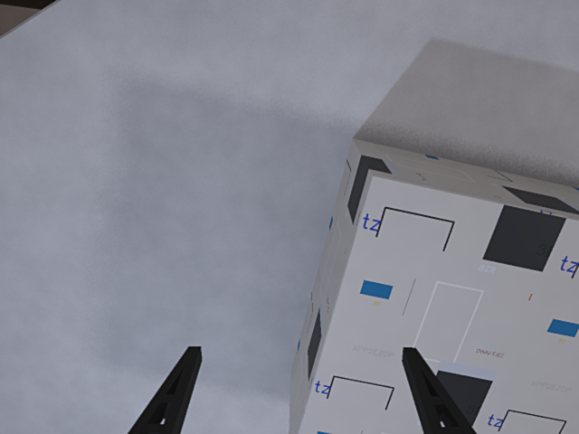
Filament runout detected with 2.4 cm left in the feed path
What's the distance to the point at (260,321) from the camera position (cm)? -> 38 cm
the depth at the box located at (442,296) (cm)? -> 26 cm
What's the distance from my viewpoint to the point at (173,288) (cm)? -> 37 cm
